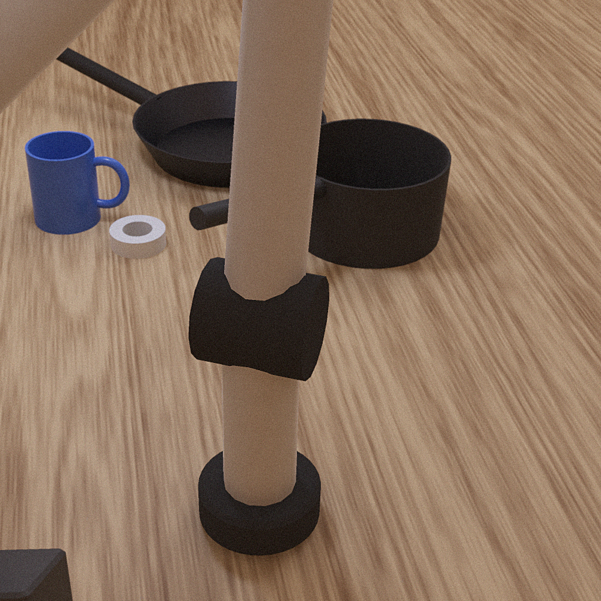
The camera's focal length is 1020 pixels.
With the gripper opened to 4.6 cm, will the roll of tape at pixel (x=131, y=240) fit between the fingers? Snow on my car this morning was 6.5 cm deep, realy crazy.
No.
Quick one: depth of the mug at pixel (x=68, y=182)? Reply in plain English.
Roughly 107.8 cm from the viewpoint.
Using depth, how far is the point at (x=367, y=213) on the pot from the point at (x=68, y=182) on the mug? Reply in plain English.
Roughly 31.8 cm.
